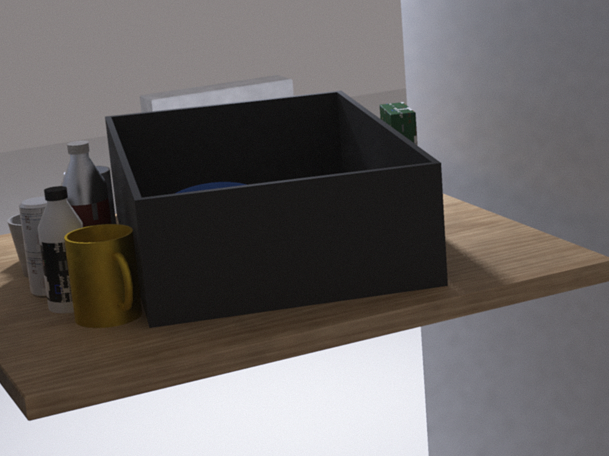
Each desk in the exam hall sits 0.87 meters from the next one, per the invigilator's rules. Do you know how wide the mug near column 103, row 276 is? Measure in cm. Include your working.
Depth: about 184.2 cm
Edge pixels: (70, 280), (136, 272)
Size in the image = sqrt((136 - 70)^2 + (280 - 272)^2) = 66 px
Focal length: about 1420 px
Physical size = depth * size in the image / focal length = 184.2 * 66 / 1420 = 8.6 cm
